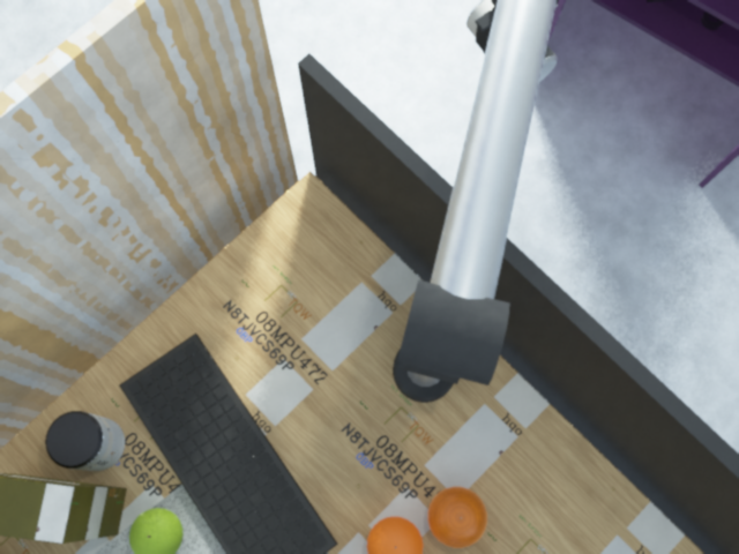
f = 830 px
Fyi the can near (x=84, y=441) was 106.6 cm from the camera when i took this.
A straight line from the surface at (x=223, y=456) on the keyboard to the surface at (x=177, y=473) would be 6.7 cm long.
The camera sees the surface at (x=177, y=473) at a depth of 114.8 cm.
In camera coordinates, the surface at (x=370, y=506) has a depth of 115.2 cm.
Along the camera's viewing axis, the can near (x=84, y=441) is 106.6 cm out.
